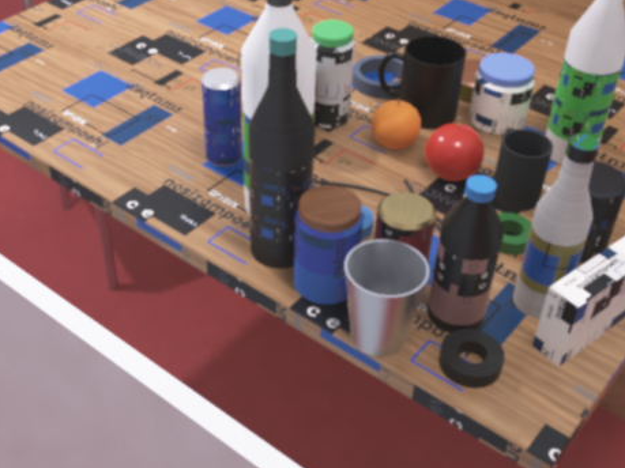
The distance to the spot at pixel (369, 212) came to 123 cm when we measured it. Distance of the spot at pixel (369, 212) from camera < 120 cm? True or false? false
